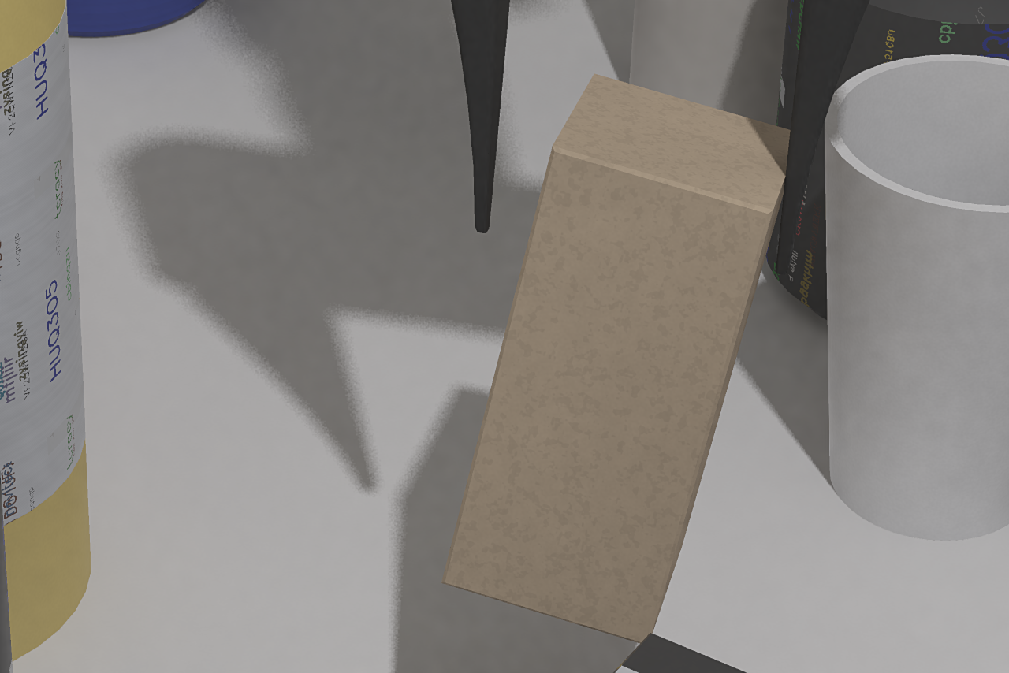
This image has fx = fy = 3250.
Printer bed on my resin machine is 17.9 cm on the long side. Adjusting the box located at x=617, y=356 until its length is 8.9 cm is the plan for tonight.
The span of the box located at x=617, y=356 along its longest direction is 11.5 cm.
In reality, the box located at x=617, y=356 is 4.8 cm wide.
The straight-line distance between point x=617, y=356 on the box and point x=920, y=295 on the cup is 11.3 cm.
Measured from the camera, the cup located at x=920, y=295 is 76 cm away.
